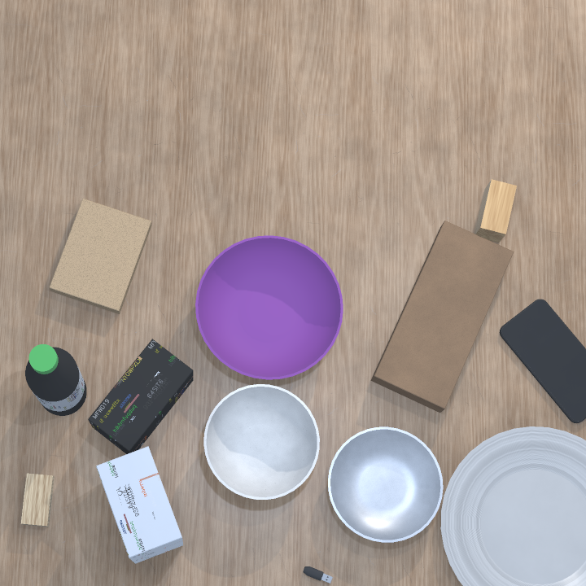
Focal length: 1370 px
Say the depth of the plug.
1.64 m

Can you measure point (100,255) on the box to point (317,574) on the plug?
0.47 m

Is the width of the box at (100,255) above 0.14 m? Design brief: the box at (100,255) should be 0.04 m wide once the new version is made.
no

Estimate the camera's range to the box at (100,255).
1.72 m

